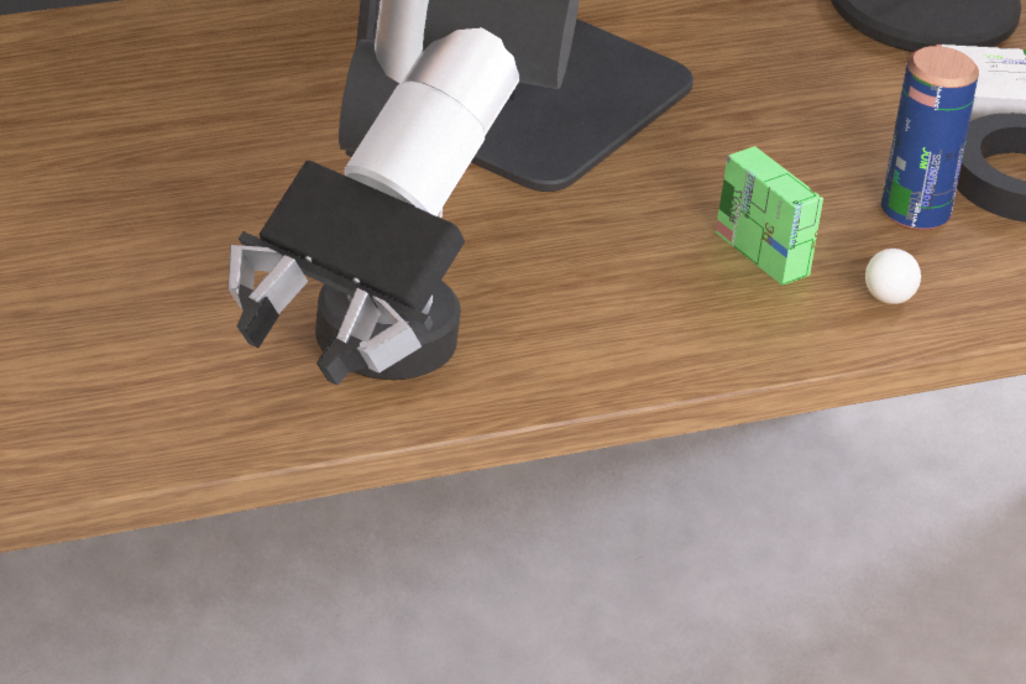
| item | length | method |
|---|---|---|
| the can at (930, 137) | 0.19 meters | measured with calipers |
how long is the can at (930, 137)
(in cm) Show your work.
Actual span = 19.0 cm (as stated)
There's nothing to calculate: the length is 19.0 cm.
